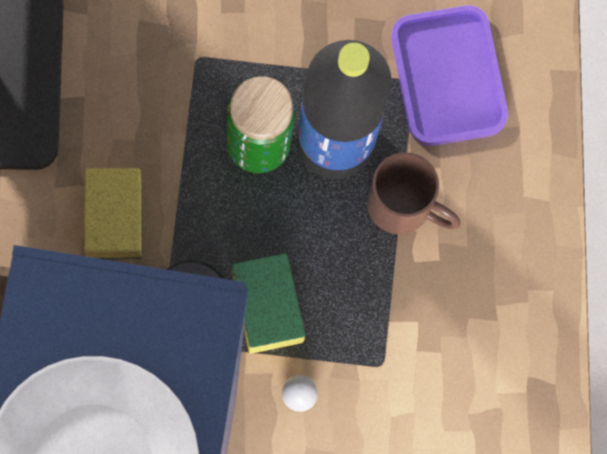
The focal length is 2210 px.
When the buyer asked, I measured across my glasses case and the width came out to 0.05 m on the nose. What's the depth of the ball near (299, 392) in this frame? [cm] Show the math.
Actual size ≈ 3.9 cm
Opposite edges: (282, 393), (317, 393)
Apparent size = 317 − 282 = 35 px
Depth = focal length × actual size / apparent size = 2210 × 3.9 / 35 = 246.3 cm
